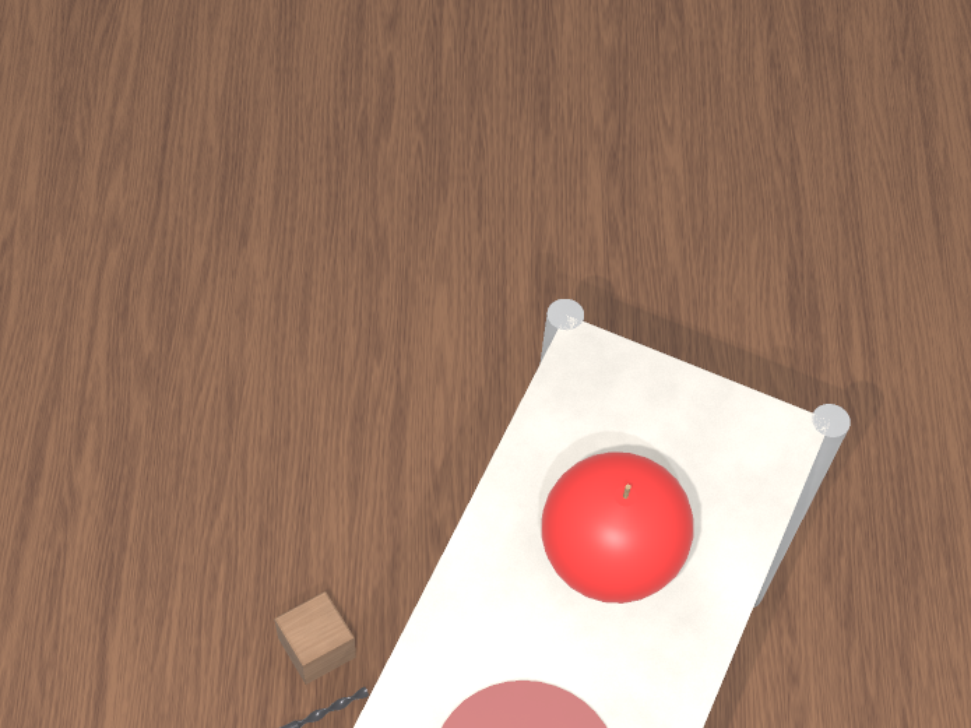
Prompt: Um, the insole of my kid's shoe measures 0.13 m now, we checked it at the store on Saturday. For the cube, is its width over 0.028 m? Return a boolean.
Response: true

